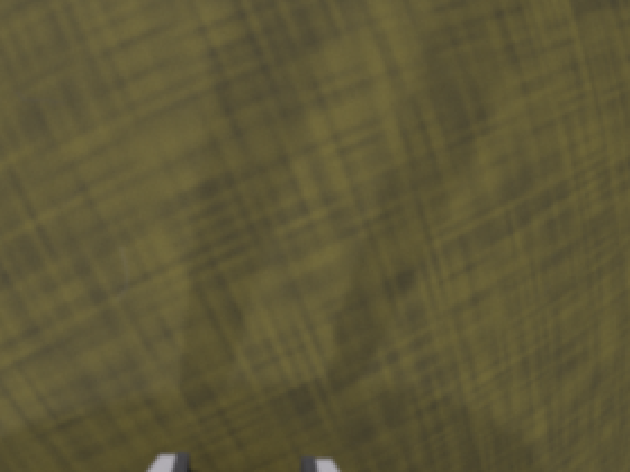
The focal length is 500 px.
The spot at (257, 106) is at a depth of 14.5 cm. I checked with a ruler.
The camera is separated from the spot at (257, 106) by 14.5 cm.
